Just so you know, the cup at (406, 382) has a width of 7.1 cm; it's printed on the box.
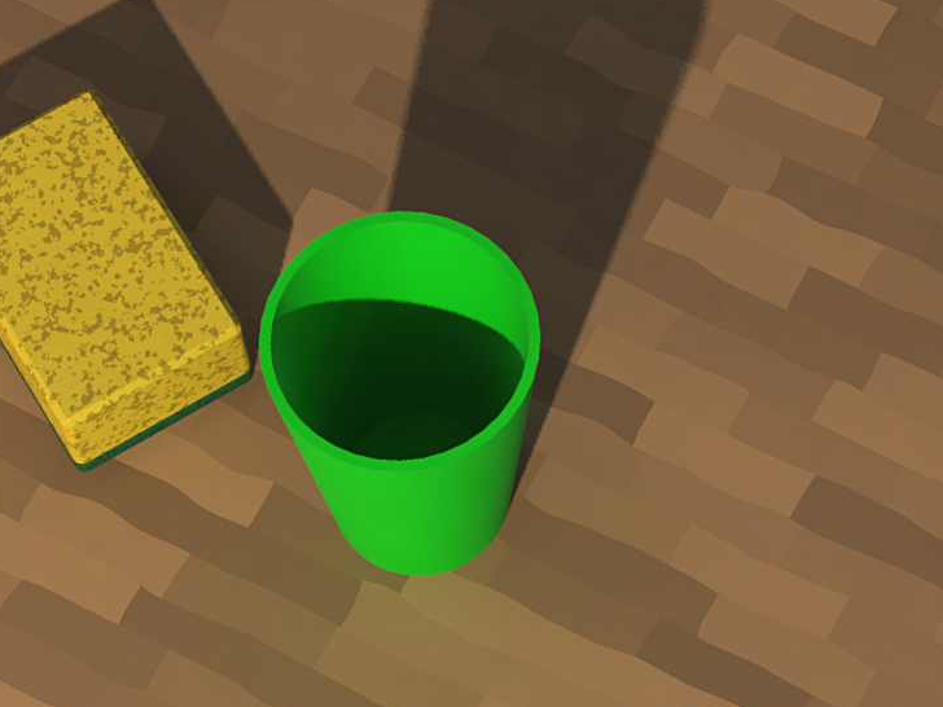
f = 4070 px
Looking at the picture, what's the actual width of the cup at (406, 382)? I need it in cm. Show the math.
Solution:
Actual span = 7.1 cm, as given
There's nothing to calculate: the width is 7.1 cm.
